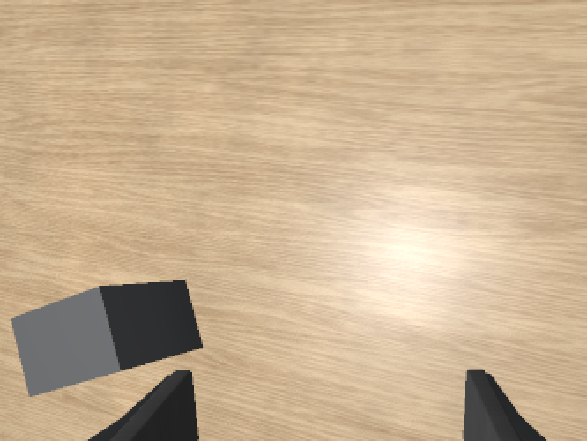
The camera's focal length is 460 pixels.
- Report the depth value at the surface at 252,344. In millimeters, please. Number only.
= 306
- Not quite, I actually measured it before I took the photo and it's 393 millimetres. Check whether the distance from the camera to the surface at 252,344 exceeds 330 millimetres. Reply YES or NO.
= YES
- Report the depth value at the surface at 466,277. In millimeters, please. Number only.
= 315
